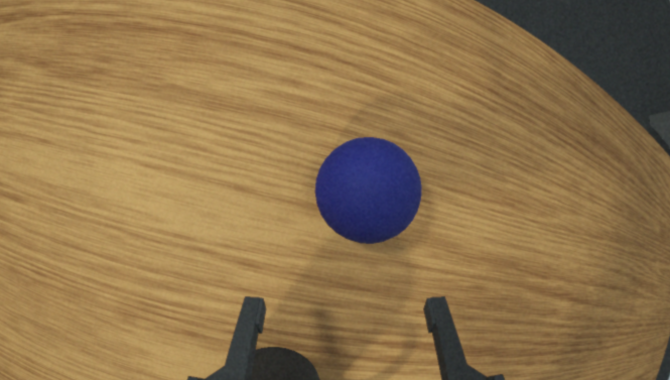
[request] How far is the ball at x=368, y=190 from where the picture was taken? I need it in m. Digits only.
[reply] 0.168
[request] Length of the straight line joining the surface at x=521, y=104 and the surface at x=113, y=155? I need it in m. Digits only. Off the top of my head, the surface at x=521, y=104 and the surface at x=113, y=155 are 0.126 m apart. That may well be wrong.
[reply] 0.36
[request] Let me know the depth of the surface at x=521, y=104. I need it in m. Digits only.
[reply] 0.277
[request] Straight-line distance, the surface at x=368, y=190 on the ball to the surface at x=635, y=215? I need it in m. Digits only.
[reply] 0.451
